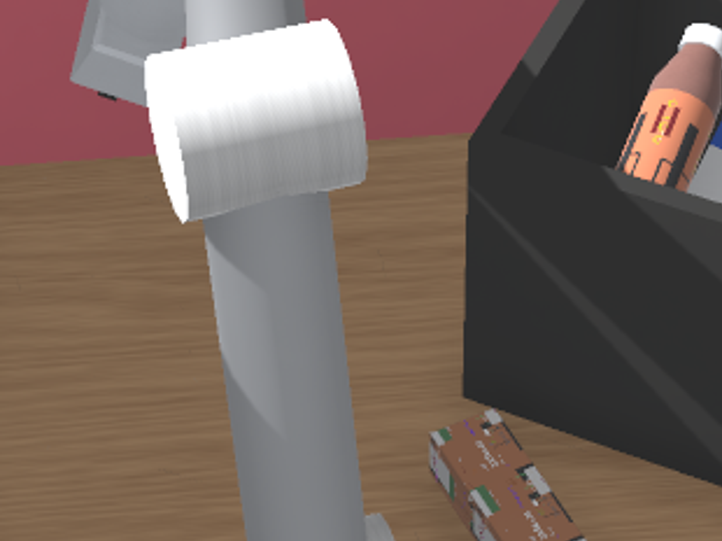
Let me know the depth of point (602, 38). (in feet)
5.7 ft, roughly.

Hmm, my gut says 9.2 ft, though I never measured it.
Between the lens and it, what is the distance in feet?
Somewhere near 5.7 ft.

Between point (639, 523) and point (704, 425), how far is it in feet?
Approximately 0.2 ft.

